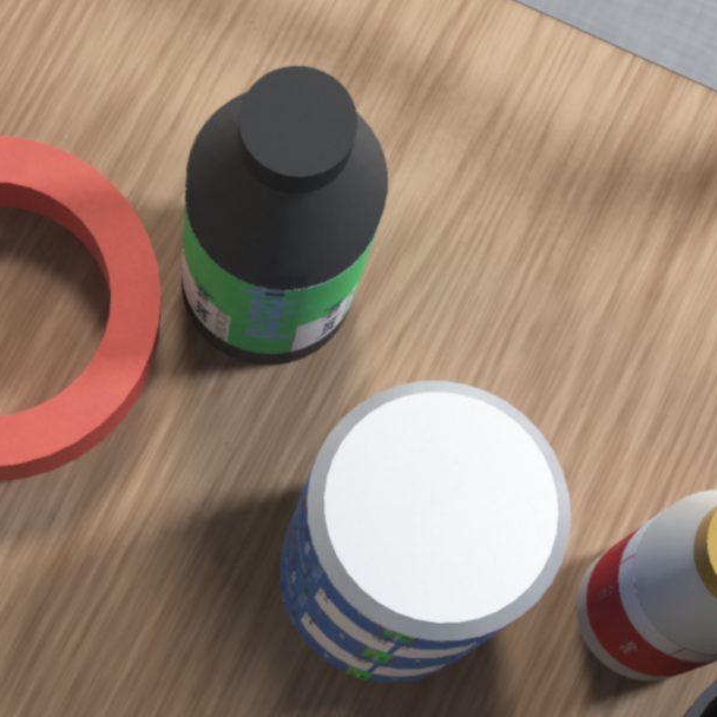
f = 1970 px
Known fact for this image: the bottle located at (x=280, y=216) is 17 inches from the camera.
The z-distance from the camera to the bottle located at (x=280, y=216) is 17 inches.
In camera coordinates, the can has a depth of 16.1 inches.
